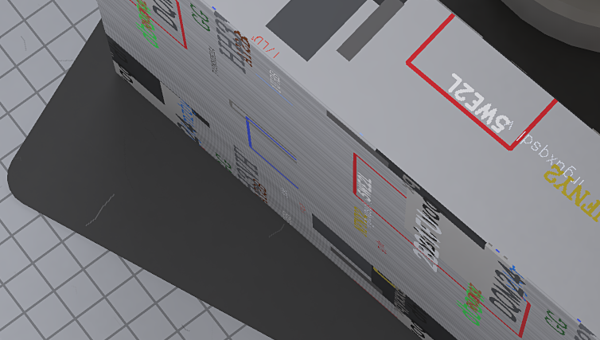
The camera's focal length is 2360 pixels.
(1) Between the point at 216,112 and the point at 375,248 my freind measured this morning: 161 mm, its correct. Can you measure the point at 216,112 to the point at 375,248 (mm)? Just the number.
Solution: 161
